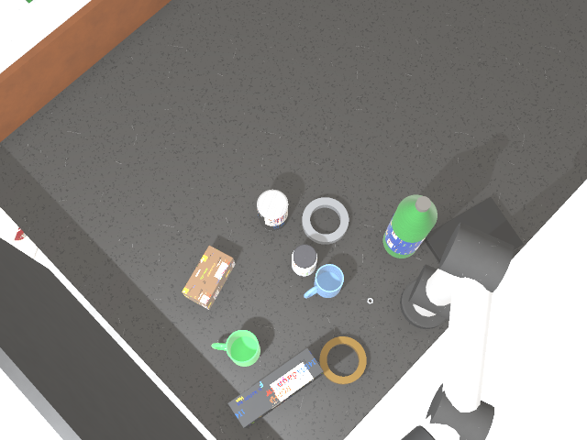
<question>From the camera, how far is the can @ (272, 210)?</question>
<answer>5.4 ft</answer>
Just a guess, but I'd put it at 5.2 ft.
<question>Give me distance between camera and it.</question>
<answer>5.4 ft</answer>
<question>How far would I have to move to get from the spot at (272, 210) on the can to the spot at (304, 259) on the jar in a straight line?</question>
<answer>0.5 ft</answer>
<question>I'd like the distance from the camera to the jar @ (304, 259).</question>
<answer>5.3 ft</answer>
